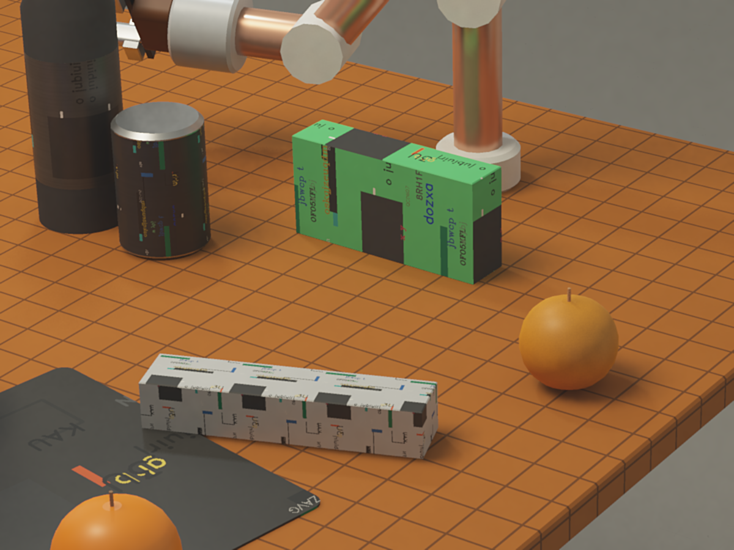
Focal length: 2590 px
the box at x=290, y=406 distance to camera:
1.78 meters
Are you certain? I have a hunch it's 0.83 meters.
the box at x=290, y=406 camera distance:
1.78 meters
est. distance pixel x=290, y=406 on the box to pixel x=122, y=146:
0.35 meters
